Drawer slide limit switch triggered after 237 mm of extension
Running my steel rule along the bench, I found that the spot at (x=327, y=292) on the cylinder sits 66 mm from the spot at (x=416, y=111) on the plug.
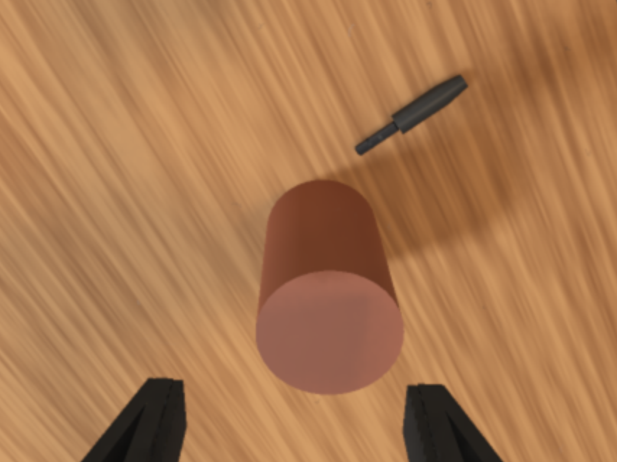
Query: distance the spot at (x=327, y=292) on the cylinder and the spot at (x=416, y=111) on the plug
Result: 66 mm
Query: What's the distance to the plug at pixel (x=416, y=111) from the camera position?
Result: 185 mm
